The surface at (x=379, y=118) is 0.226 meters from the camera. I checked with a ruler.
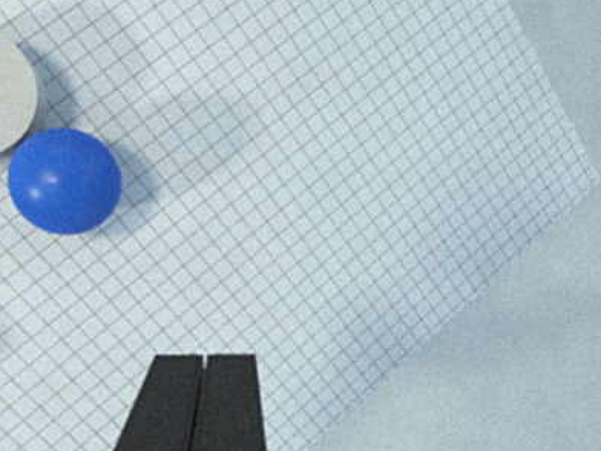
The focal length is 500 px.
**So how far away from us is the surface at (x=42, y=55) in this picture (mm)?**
around 178 mm

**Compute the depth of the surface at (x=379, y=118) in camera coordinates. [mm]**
226 mm

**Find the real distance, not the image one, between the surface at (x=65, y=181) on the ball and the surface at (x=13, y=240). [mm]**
around 49 mm

